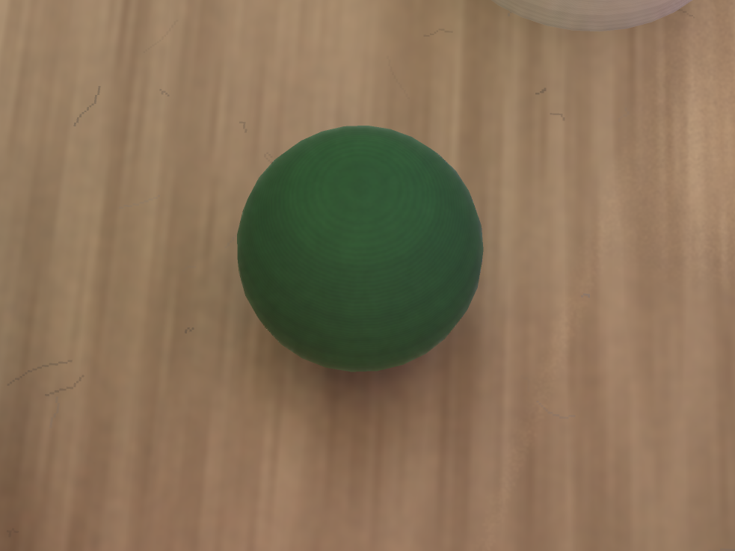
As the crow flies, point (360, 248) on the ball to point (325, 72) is 3 inches.
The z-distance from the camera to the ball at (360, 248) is 15 inches.
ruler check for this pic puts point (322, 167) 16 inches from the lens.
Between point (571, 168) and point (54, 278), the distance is 4 inches.
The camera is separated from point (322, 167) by 16 inches.
